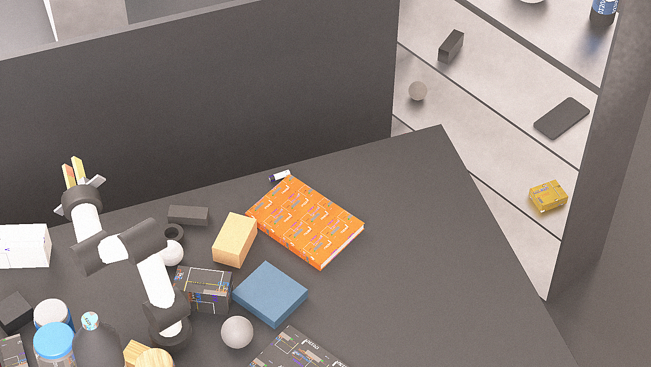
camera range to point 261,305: 2.52 meters.
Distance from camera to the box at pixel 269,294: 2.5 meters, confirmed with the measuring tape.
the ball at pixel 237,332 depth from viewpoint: 2.4 meters.
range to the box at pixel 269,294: 2.5 meters.
